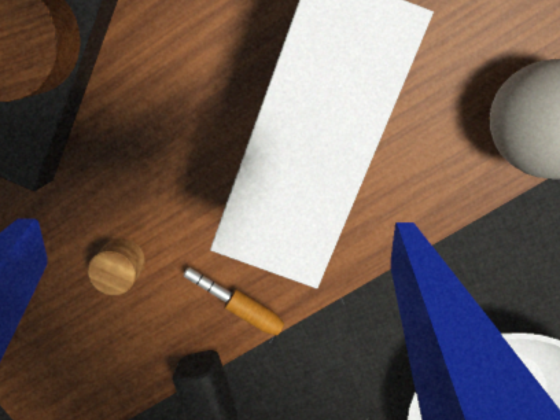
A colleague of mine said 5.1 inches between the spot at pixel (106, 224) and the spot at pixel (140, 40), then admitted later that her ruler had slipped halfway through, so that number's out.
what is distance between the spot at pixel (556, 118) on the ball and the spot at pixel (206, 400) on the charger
9.2 inches.

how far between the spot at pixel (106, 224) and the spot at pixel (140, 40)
4.2 inches.

